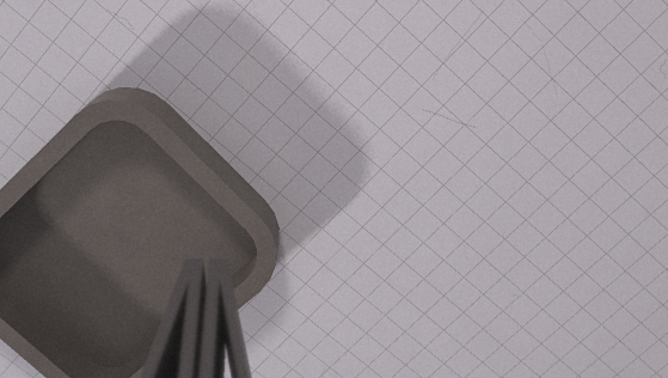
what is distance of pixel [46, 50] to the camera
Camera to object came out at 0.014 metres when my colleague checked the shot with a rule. I think there's been a mix-up: it looks like 0.311 metres, not 0.014 metres.
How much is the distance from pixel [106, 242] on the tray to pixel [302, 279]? Looks like 0.085 metres.
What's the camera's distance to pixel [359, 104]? Estimated at 0.32 metres.
